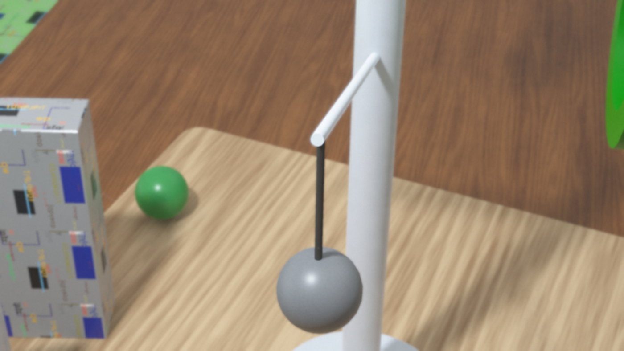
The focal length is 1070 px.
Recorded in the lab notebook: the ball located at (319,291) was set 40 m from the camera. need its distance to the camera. Roughly 0.432 m. The 40 m figure must have the wrong number or unit.
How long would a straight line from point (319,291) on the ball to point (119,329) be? 0.386 m
